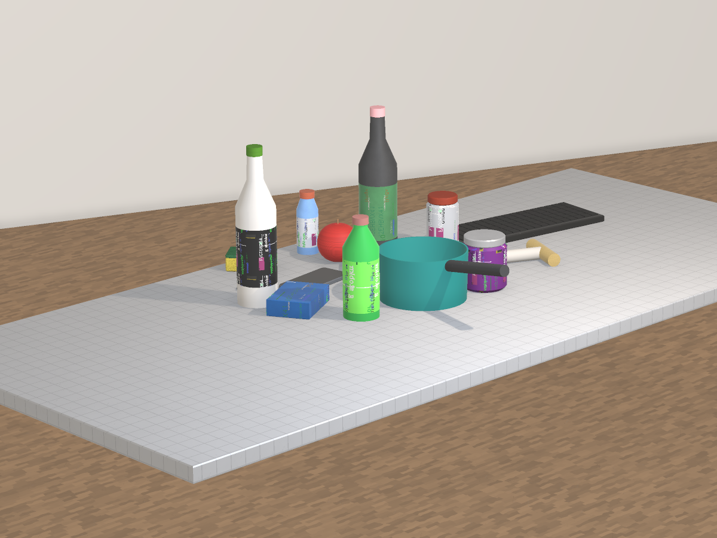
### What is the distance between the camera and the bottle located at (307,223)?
4.98 m

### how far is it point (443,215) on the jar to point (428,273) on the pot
0.33 m

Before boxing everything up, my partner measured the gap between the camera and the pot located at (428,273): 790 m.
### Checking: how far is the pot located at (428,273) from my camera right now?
That 790 m doesn't fit this picture. I'd estimate 4.63 m.

